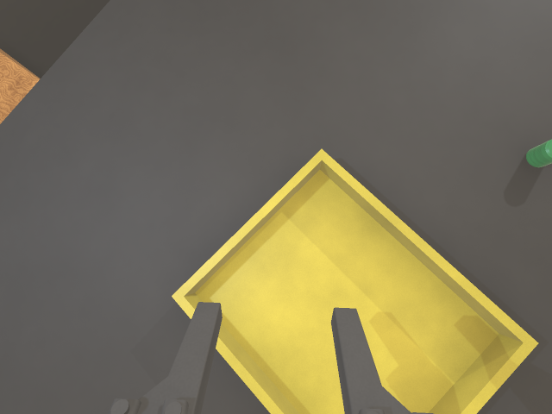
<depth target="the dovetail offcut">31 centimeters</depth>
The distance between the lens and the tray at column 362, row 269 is 24 centimeters.
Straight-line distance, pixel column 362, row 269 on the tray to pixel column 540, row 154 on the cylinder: 17.2 centimeters.
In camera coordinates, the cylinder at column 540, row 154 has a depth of 23.3 centimeters.
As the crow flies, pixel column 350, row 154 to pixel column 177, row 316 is 21.1 centimeters.
